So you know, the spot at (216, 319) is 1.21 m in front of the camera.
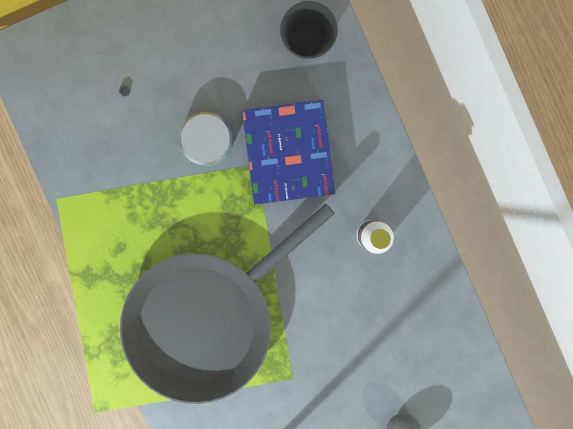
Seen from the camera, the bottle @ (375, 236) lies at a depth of 1.12 m.
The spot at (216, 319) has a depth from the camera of 1.21 m.
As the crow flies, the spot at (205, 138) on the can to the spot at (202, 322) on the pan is 0.22 m.
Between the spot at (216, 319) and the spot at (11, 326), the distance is 0.76 m.
